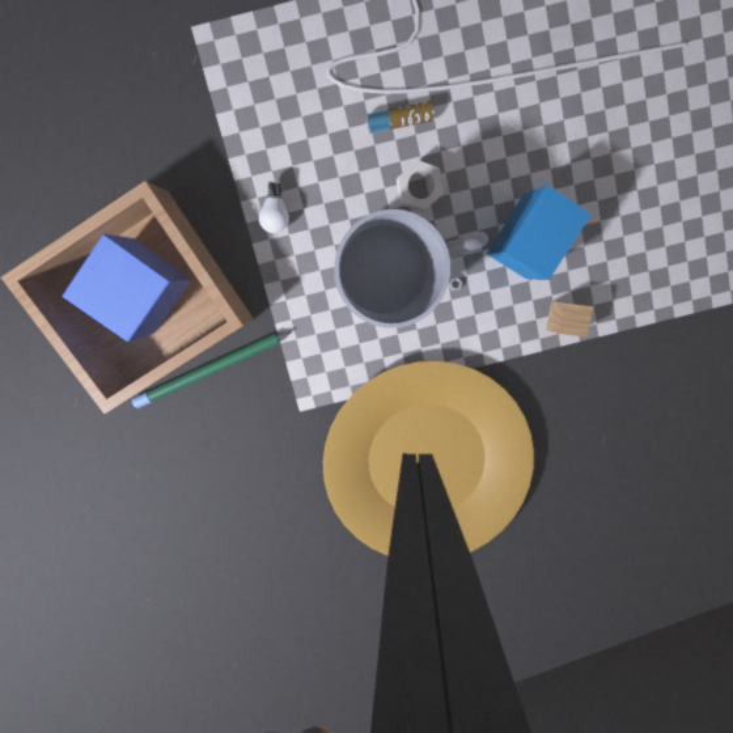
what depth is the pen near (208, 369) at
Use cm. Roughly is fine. It's about 42cm away.
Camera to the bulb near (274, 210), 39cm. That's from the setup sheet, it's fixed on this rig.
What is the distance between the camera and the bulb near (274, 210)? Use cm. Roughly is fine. Based on your figure, 39cm.
